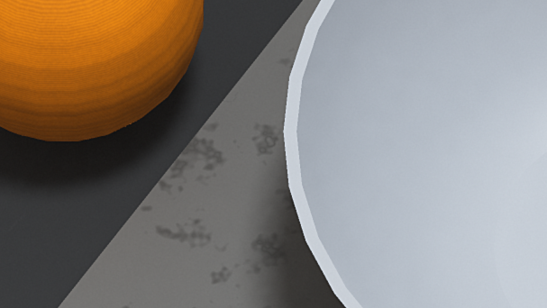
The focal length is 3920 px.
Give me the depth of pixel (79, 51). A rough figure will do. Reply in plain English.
The distance from the camera to pixel (79, 51) is 36 in.
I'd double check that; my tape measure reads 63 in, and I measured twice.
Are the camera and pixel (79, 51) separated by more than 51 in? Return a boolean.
True
